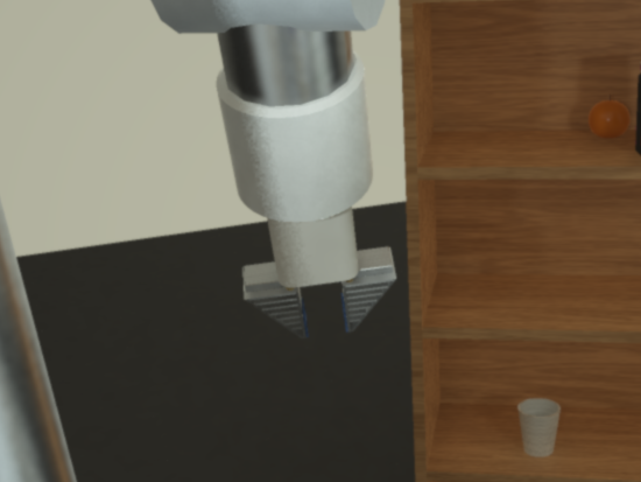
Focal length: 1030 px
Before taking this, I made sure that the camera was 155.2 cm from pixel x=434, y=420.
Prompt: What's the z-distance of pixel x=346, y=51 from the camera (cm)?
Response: 44.4

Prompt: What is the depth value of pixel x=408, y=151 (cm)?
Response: 130.9

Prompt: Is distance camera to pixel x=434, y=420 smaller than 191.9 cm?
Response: yep

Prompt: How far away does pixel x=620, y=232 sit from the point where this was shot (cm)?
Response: 150.1

